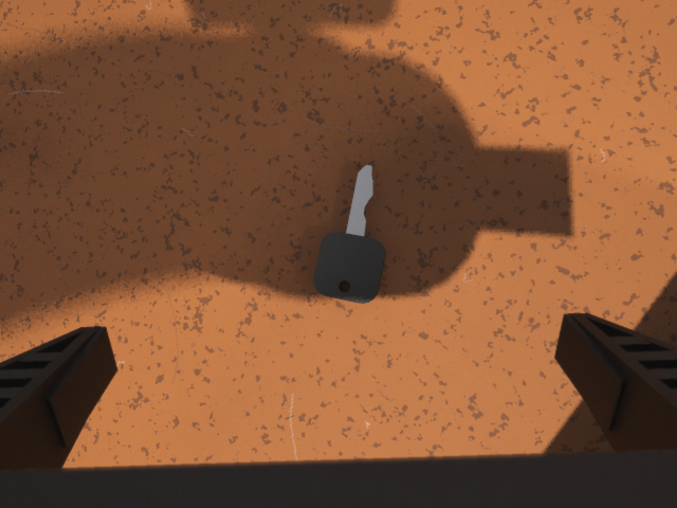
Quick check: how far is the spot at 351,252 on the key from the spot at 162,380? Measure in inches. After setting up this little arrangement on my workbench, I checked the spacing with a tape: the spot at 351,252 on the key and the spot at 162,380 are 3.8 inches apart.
3.8 inches
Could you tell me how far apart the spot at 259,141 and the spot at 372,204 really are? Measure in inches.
About 2.2 inches
